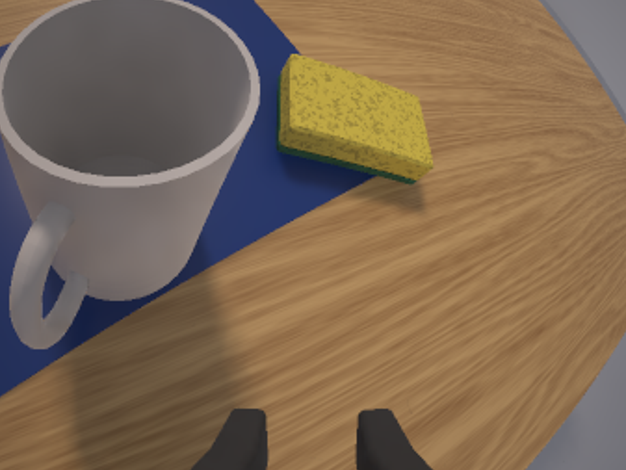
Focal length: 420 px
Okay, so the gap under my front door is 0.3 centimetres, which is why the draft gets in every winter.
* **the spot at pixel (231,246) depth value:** 21.8 centimetres.
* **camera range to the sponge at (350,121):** 25.6 centimetres.
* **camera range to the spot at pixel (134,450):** 15.8 centimetres.
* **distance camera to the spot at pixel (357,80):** 27.7 centimetres.
